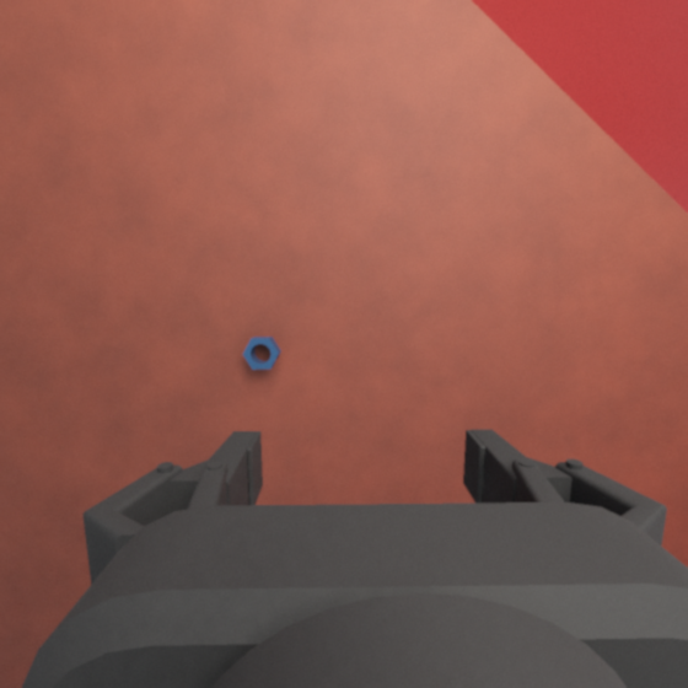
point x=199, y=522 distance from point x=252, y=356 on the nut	33.2 centimeters
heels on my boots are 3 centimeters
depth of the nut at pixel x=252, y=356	39.3 centimeters
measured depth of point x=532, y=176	38.1 centimeters
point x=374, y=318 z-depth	40 centimeters
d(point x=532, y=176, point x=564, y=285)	11.6 centimeters
